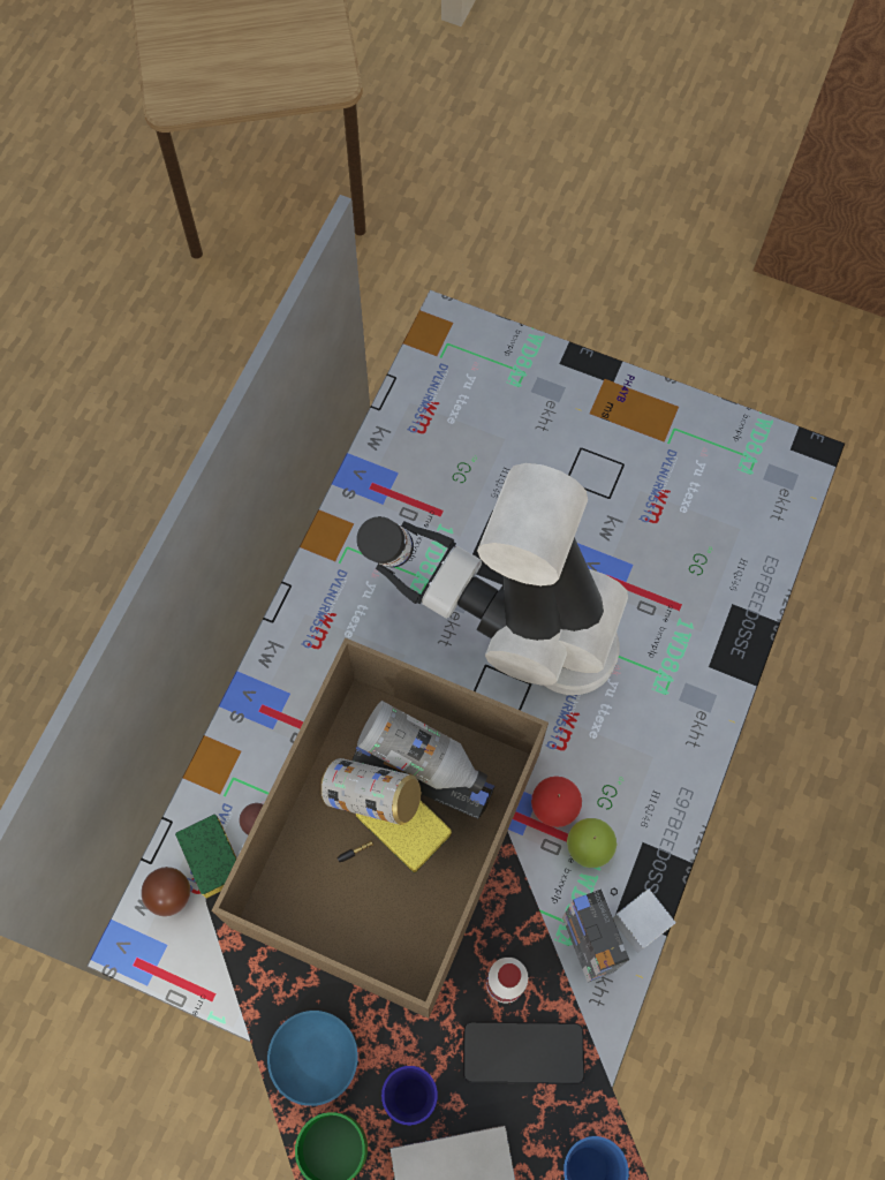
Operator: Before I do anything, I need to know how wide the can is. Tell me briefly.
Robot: The can measures 0.06 m across.
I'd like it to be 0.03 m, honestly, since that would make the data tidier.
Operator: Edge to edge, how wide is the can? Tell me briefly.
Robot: The true width of the can is 0.06 m.
